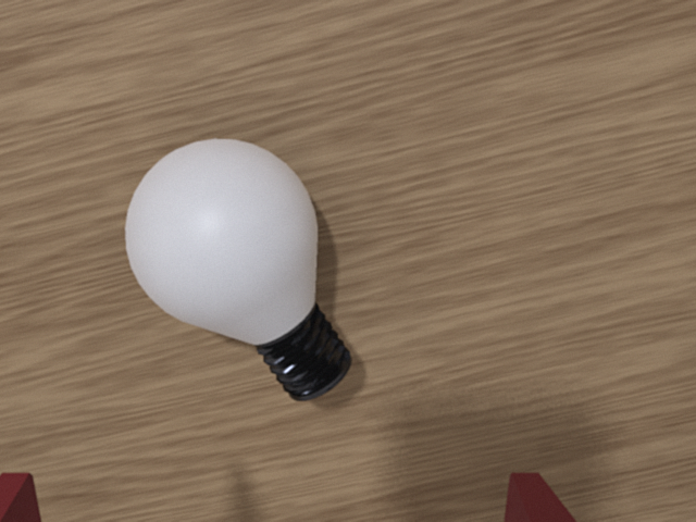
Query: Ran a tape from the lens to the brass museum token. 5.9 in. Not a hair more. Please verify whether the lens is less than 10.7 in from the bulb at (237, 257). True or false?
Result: True.
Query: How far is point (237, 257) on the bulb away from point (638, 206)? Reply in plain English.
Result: Around 5.9 in.
